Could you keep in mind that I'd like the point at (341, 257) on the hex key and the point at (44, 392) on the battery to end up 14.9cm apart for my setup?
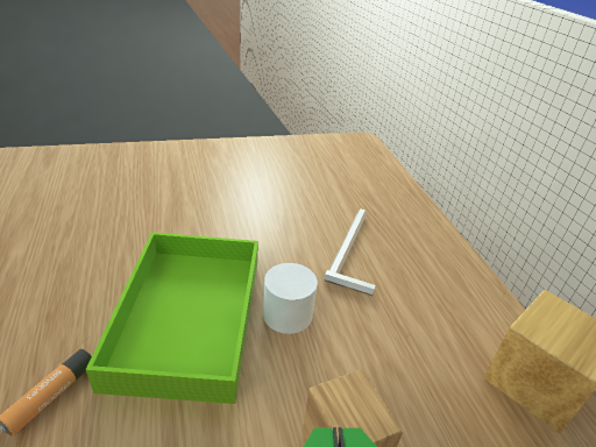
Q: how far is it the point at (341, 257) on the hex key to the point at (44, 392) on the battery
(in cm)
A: 18.1cm.
